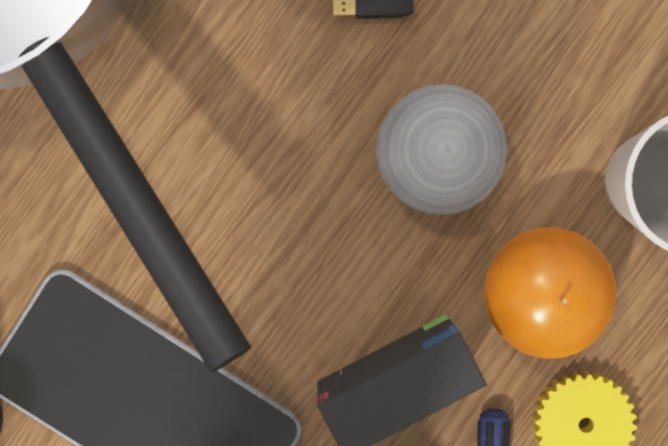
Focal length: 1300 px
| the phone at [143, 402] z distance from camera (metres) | 0.701 |
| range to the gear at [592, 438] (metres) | 0.699 |
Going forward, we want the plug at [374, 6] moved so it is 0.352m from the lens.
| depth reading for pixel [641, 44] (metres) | 0.702 |
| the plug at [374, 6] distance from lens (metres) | 0.688 |
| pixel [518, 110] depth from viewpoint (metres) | 0.703 |
